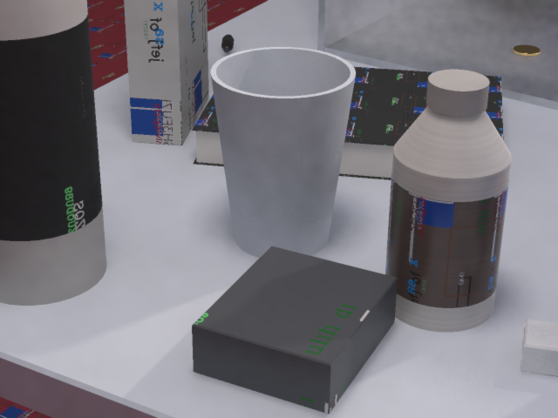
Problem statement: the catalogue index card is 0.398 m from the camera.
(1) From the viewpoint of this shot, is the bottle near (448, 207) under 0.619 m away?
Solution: Yes
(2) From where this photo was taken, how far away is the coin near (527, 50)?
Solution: 0.935 m
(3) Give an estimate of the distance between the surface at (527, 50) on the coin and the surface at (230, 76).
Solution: 0.392 m
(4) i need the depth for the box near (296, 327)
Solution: 0.521 m
